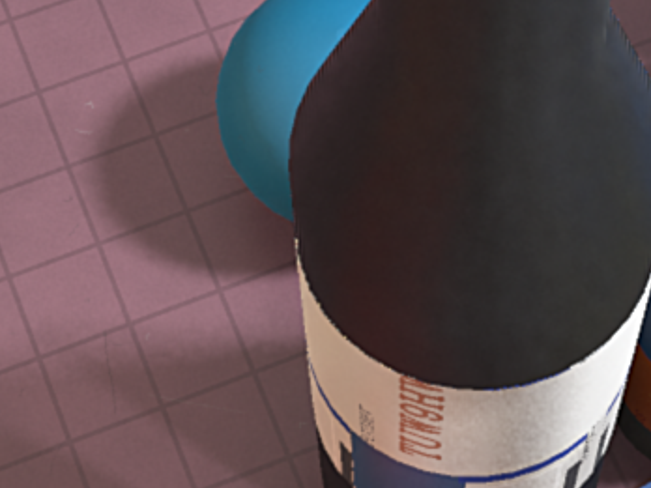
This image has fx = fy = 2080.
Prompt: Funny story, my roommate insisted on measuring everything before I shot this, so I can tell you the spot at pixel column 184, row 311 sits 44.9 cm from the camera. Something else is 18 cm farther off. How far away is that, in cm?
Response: 62.9 cm.

